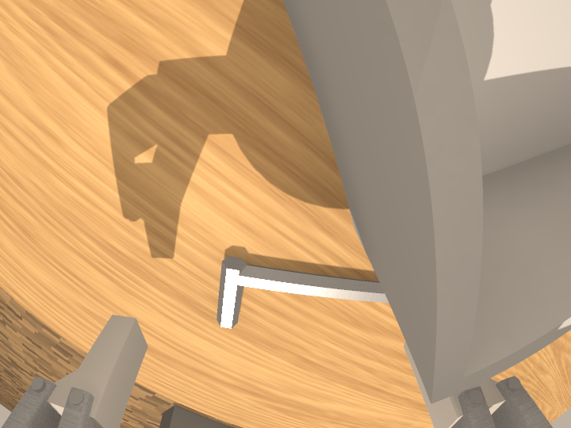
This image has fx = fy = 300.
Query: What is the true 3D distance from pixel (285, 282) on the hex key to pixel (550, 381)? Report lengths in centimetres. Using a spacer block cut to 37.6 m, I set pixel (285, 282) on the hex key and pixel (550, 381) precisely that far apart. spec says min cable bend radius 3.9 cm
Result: It looks closer to 37.6 cm, so I'd double-check that 37.6 m.
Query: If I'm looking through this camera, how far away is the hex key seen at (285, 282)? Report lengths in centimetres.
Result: approx. 10.9 cm
